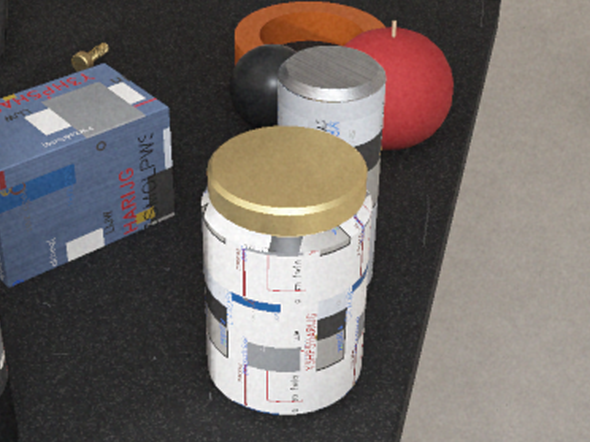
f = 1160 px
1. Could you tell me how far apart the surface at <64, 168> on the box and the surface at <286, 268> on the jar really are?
About 177mm.
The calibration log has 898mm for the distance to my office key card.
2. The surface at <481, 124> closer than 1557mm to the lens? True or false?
False.
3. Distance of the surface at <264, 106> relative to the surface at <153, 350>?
About 209mm.
